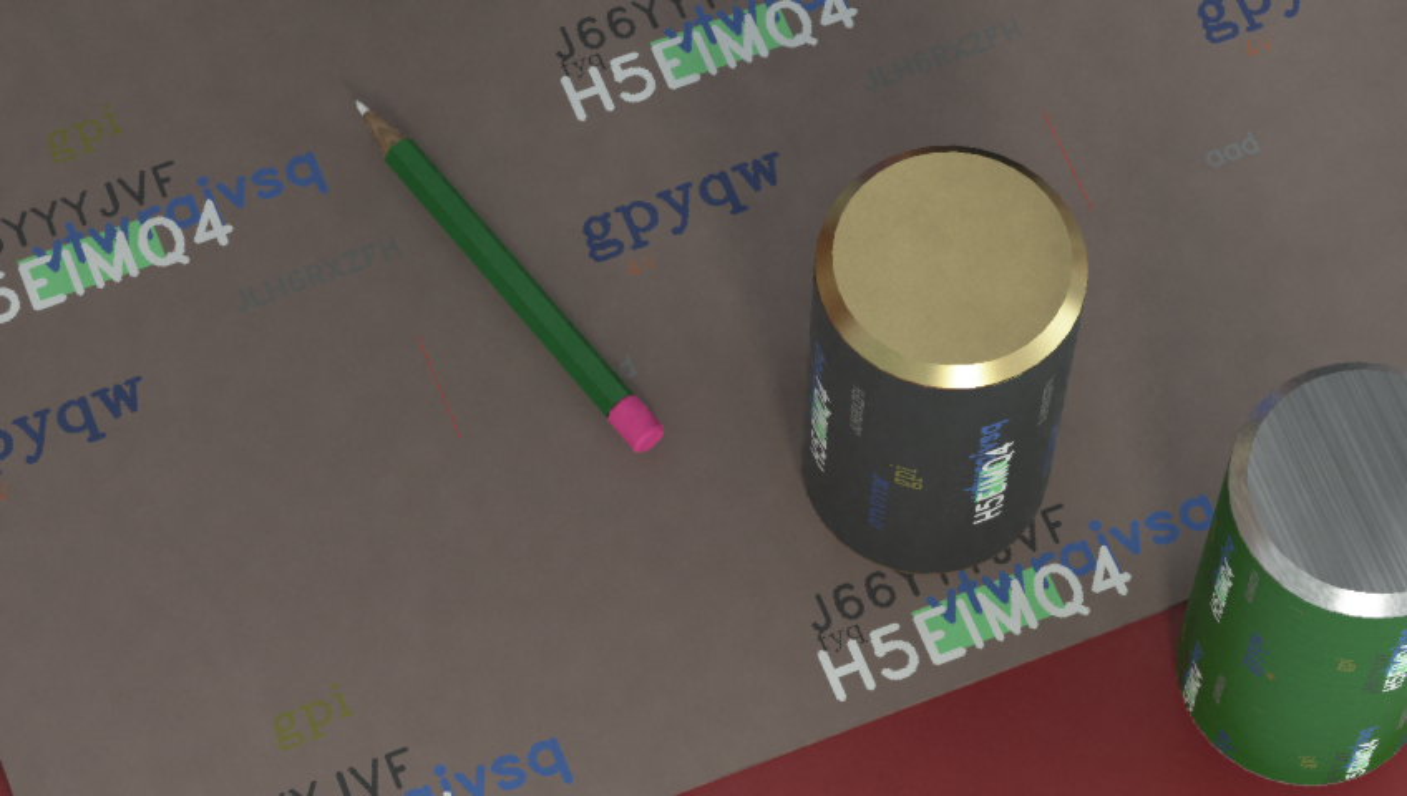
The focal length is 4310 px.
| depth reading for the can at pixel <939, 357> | 40 inches |
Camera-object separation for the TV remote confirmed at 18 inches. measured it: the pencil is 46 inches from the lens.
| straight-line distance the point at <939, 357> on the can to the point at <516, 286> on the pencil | 7 inches |
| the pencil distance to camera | 46 inches |
